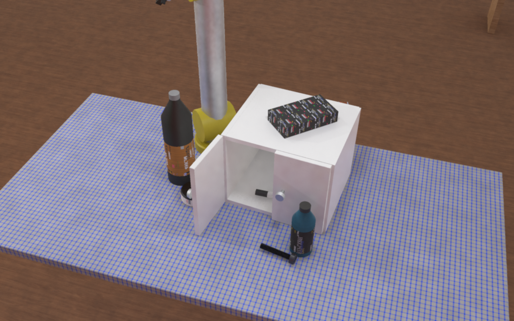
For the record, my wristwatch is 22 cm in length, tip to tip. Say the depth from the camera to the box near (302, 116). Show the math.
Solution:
True size ≈ 17.7 cm
Edge pixels: (273, 125), (333, 107)
Apparent size = √((333 - 273)² + (125 - 107)²) = 63 px
Focal length ≈ 560 px
Depth = focal length × true size / apparent size = 560 × 17.7 / 63 = 157.3 cm
